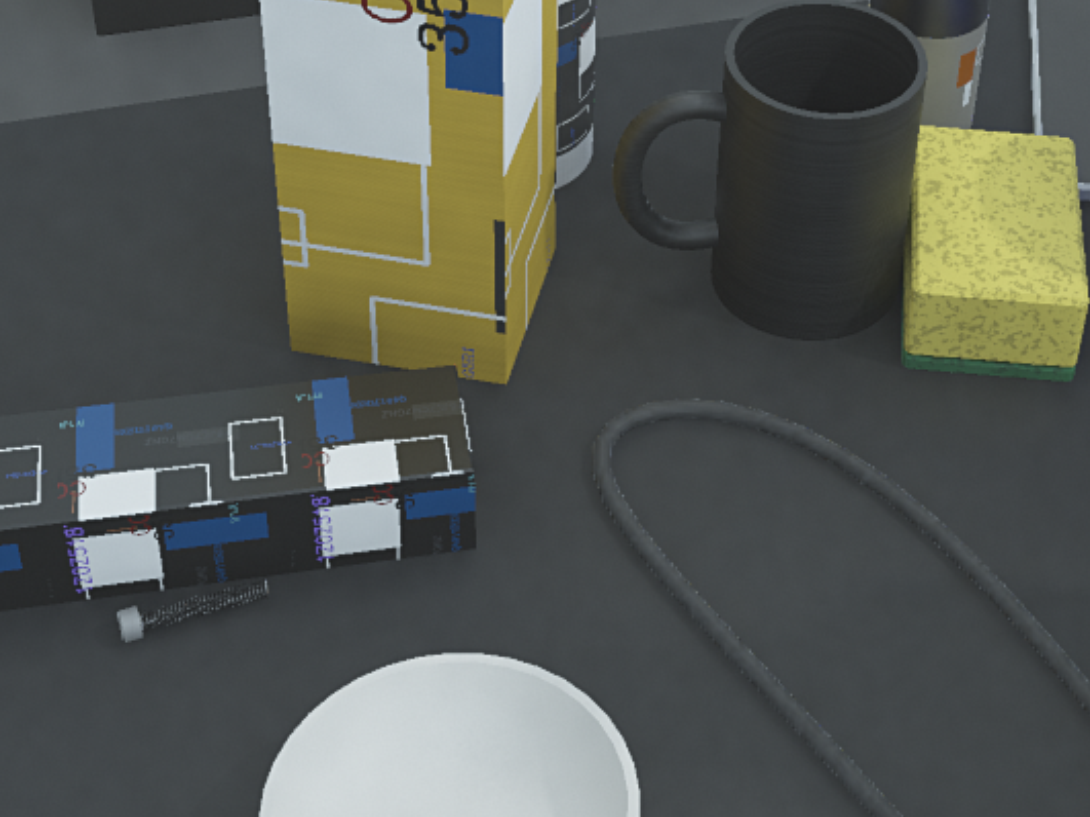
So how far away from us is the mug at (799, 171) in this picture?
725 mm
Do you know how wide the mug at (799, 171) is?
99 mm
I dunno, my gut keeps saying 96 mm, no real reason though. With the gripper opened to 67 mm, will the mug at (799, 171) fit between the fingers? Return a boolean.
false
